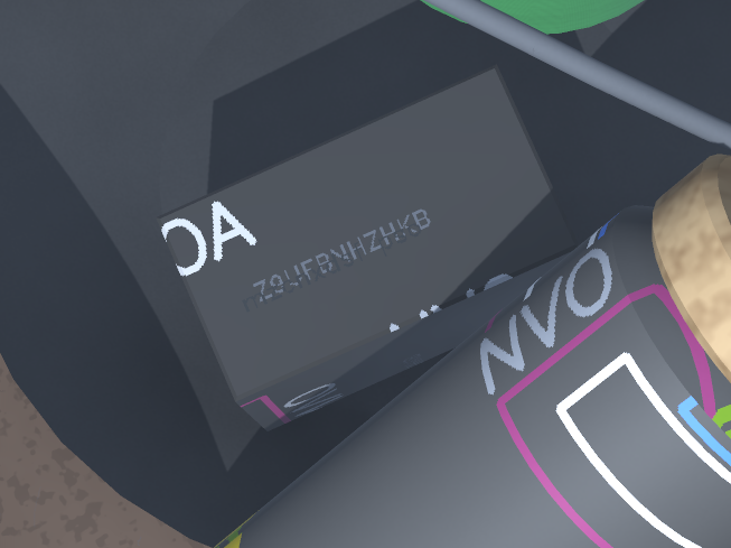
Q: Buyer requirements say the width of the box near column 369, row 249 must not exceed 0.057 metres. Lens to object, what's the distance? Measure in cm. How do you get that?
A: Actual span ≈ 7.4 cm
Opposite edges: (204, 327), (546, 174)
Apparent span = √((546 − 204)² + (327 − 174)²) = 375 px
Focal length ≈ 2490 px
Distance = focal length × actual span ÷ apparent span = 2490 × 7.4 ÷ 375 = 49.1 cm
